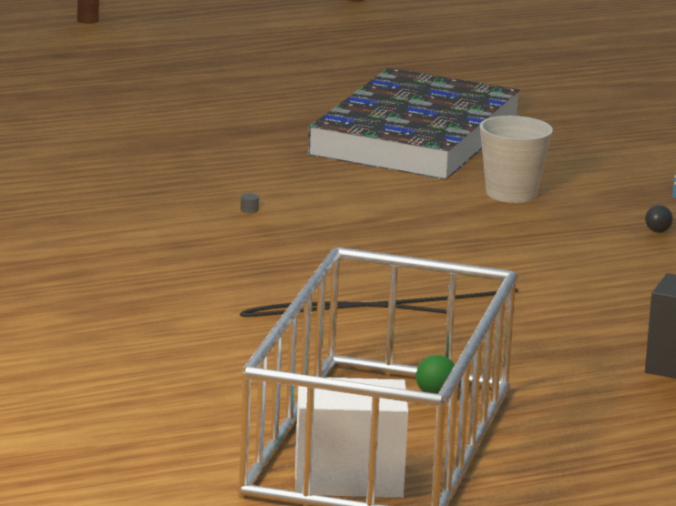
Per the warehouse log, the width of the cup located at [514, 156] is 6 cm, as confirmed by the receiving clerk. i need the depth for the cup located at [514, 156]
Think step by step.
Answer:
Actual size = 6.0 cm (as stated)
Opposite edges: (483, 159), (545, 159)
Size in pixels = 545 - 483 = 62 px
Focal length ≈ 2940 px
Depth = focal length × actual size / size in pixels = 2940 × 6.0 / 62 = 284.5 cm
